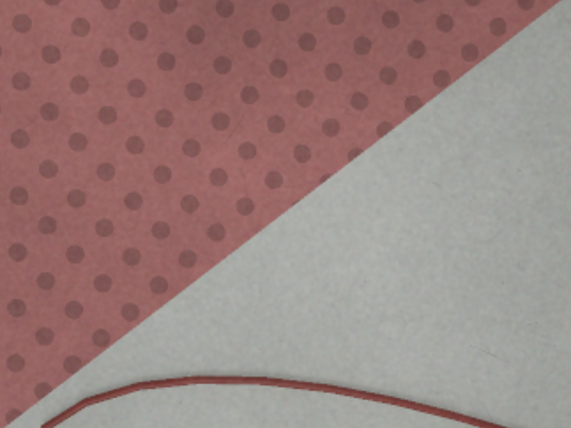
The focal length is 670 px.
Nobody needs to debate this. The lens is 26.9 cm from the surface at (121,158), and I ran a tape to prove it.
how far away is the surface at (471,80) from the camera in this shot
27.7 cm
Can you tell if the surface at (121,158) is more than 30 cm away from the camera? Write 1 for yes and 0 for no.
0
